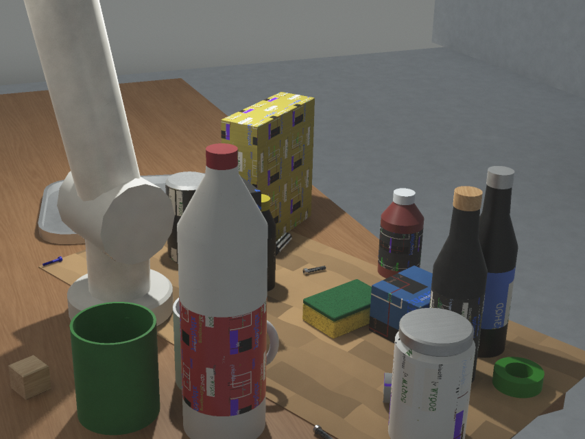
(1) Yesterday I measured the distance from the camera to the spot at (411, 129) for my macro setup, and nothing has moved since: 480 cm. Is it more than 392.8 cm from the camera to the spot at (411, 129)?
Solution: yes
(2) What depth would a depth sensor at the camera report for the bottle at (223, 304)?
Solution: 87.7 cm
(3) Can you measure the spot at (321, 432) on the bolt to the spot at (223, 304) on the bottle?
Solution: 19.1 cm
